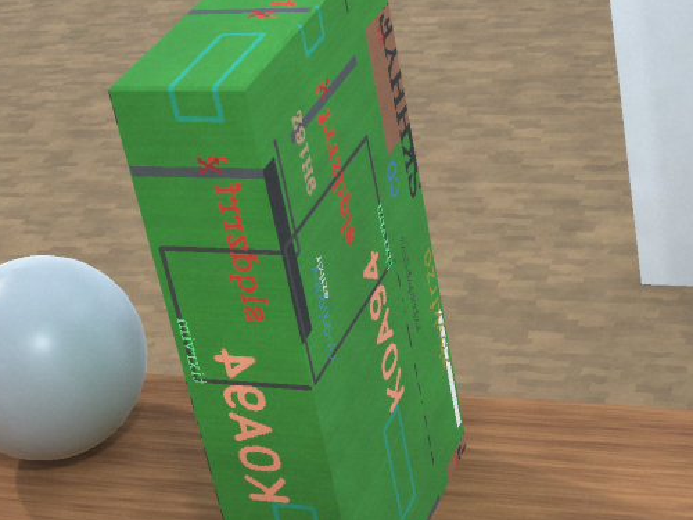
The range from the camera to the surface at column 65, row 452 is 55.4 cm.
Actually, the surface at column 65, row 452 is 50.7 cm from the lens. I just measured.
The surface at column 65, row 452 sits 50.7 cm from the camera.
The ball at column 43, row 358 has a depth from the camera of 48.8 cm.
